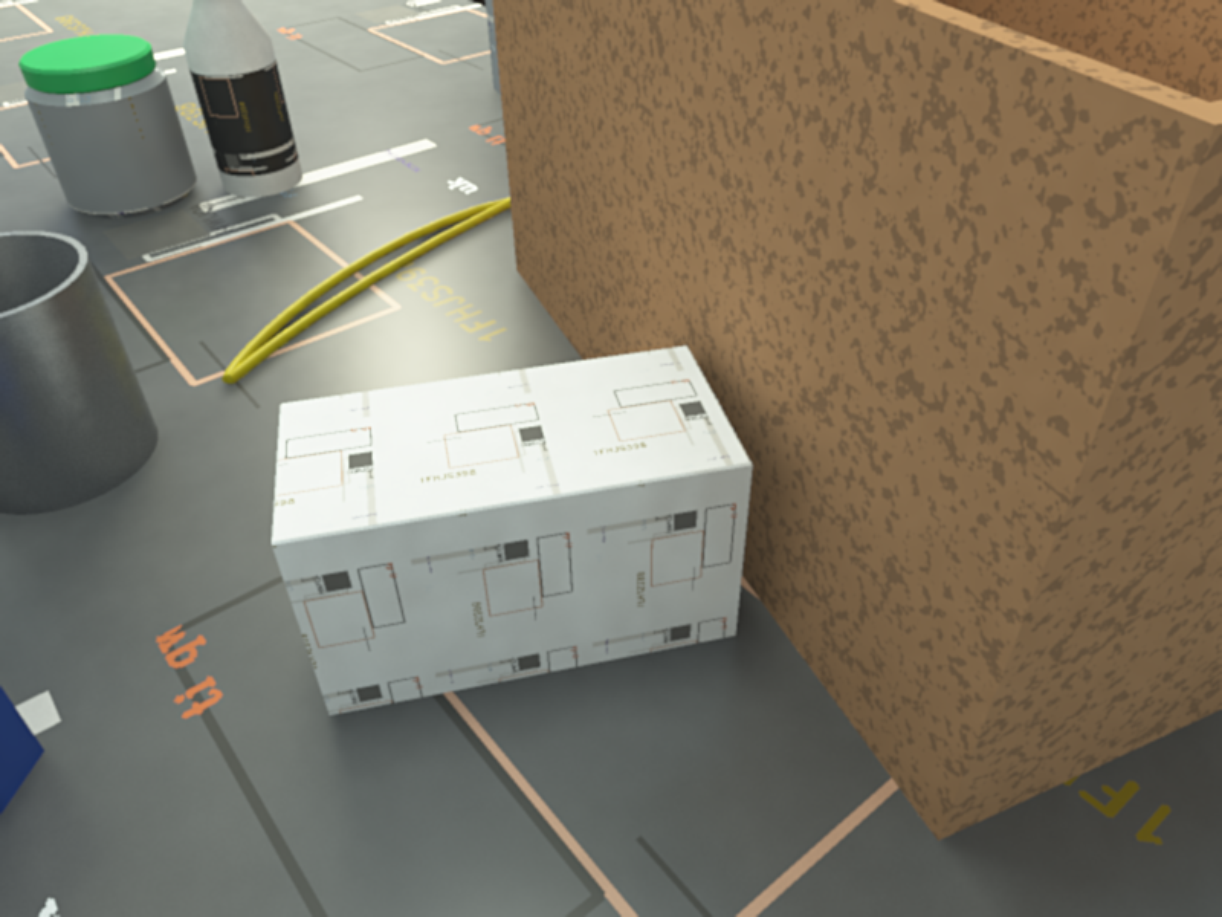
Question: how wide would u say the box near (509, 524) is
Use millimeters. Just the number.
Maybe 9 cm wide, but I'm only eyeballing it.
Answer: 147

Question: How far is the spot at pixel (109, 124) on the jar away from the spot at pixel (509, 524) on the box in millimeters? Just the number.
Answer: 479

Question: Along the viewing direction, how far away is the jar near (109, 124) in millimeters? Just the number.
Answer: 601

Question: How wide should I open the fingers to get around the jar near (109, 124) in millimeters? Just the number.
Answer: 84

